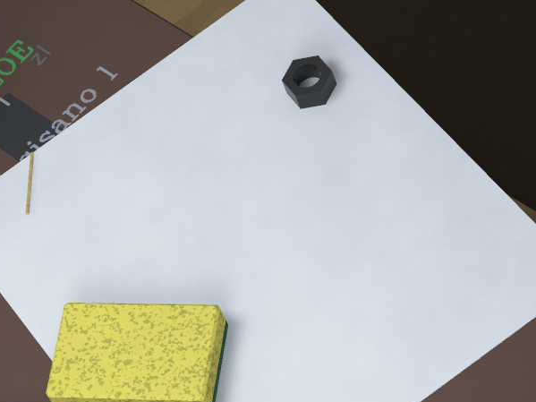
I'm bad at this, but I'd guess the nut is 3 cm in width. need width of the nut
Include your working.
Distance from the camera ≈ 167.6 cm
Opposite edges: (285, 86), (334, 77)
Apparent size = √((334 − 285)² + (86 − 77)²) = 50 px
Focal length ≈ 2340 px
Physical size = distance from the camera × apparent size ÷ focal length = 167.6 × 50 ÷ 2340 = 3.6 cm
